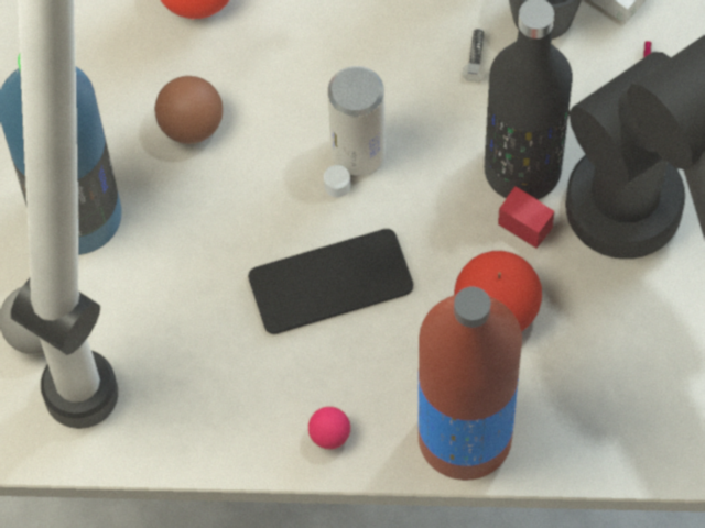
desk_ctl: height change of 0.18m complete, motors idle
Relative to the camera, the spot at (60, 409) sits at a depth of 2.4m.
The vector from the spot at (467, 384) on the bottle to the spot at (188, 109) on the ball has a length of 0.5m.
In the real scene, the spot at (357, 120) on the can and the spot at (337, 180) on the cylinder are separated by 0.1m, point to point.
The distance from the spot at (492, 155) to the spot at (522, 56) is 0.2m.
